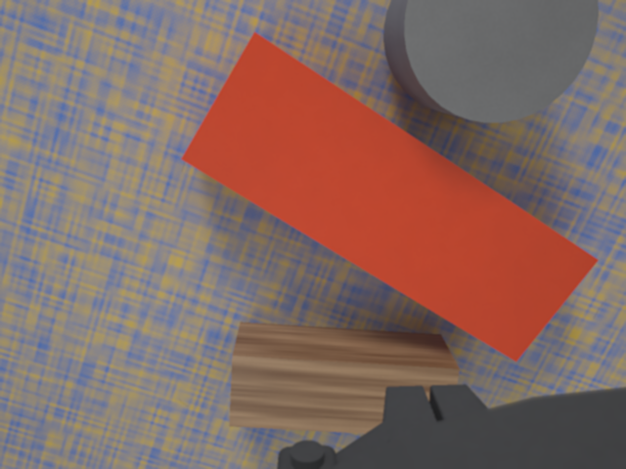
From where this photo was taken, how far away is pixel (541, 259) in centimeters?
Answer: Around 18.6 cm
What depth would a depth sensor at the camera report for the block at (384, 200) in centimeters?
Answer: Around 17.9 cm
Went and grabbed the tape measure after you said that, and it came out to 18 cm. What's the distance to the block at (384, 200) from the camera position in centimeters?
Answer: 18 cm
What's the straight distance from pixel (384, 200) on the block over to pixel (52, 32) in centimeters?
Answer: Around 12.4 cm
